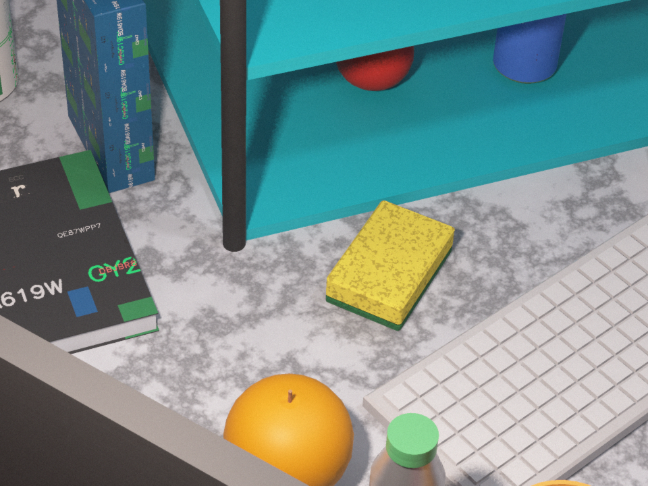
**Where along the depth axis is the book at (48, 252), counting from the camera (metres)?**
1.2 m

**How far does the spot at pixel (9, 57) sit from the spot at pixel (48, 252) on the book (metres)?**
0.201 m

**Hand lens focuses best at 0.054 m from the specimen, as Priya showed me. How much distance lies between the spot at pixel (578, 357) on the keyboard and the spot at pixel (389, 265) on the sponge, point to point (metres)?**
0.15 m

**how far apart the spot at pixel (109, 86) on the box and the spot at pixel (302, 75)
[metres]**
0.213 m

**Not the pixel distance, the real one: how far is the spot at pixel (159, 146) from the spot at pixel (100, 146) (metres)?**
0.071 m

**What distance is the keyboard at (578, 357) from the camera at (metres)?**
1.154 m

